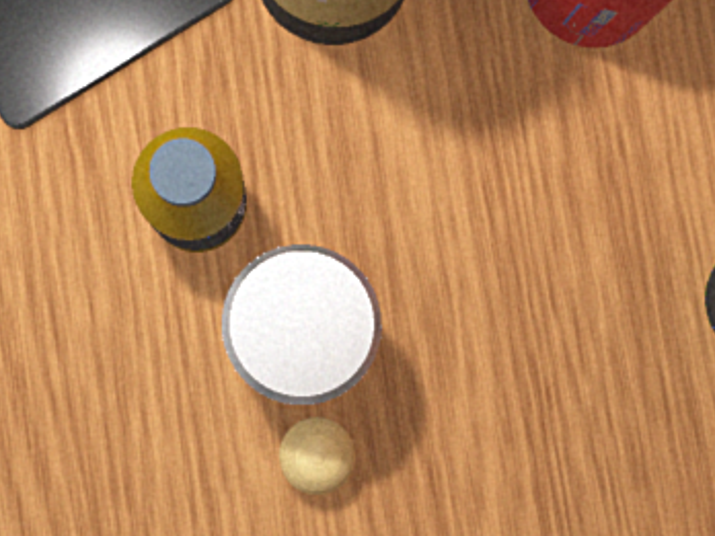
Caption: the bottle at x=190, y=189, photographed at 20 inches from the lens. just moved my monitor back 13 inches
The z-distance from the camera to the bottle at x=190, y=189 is 20 inches.
